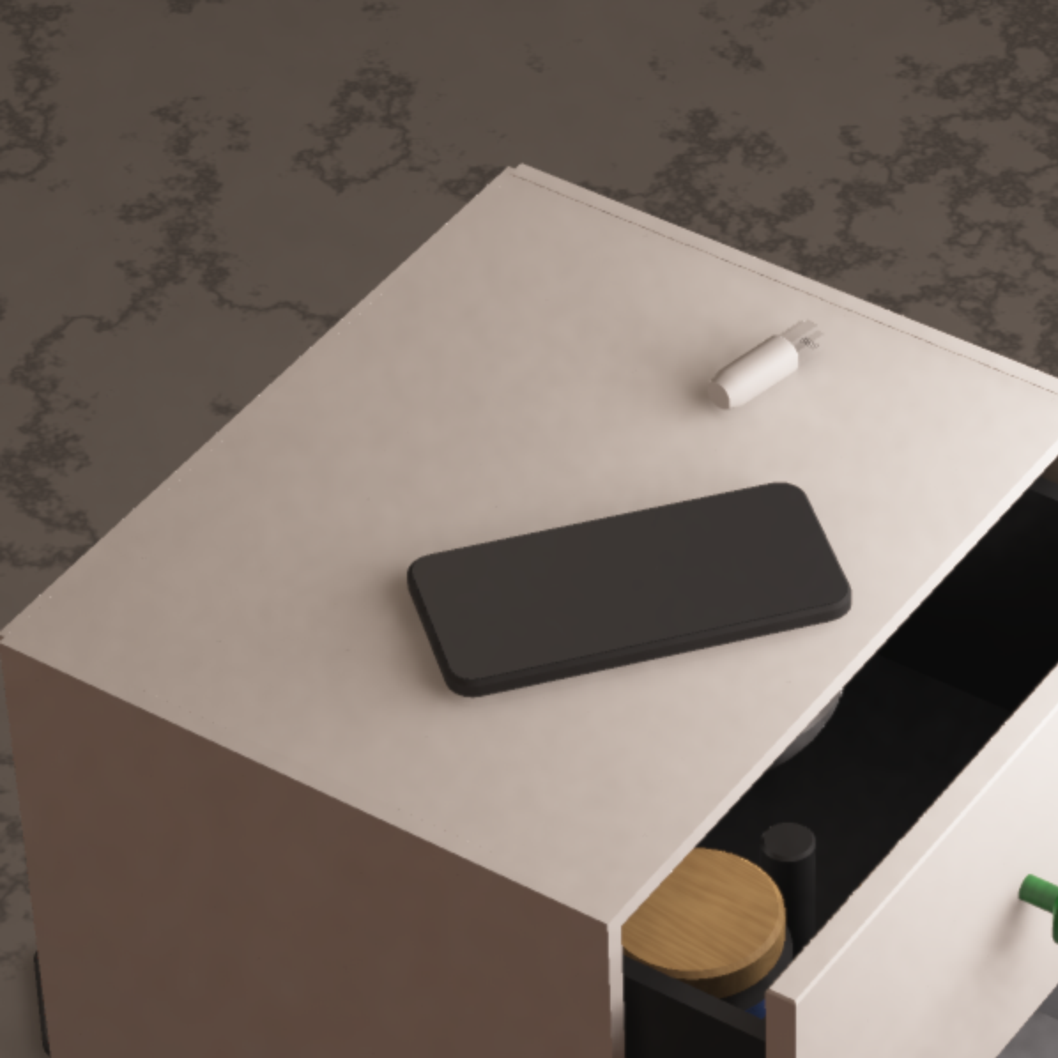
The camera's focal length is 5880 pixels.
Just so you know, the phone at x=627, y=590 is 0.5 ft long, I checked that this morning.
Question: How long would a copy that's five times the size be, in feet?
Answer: That would be 2.5 ft.

